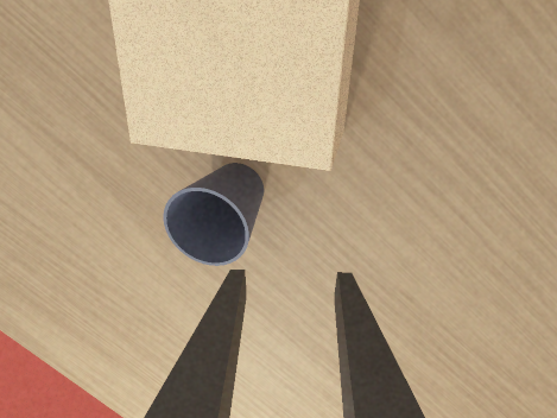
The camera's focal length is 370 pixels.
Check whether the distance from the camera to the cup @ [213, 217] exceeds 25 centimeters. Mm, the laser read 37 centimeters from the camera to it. Yes
